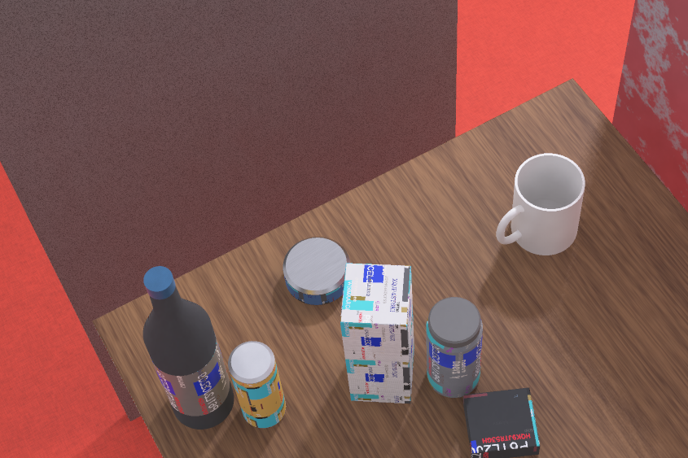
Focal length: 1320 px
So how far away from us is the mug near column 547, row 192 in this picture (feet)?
about 5.6 ft
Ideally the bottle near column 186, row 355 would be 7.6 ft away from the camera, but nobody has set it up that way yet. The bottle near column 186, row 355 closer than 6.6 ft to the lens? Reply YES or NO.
YES
